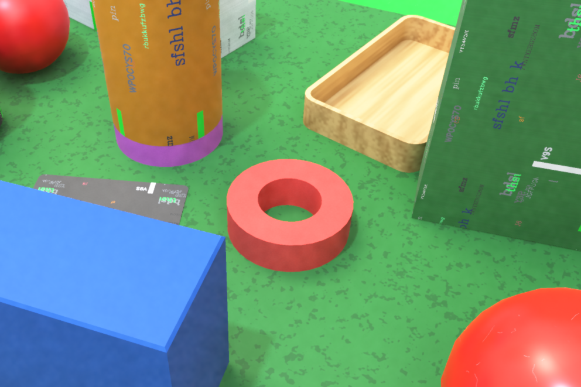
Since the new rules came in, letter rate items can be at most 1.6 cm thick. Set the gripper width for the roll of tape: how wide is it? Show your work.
Depth ≈ 31.9 cm
Edges: (227, 215), (351, 215)
Span in pixels = 351 − 227 = 124 px
Focal length ≈ 660 px
Actual span = depth × span in pixels ÷ focal length = 31.9 × 124 ÷ 660 = 6.0 cm
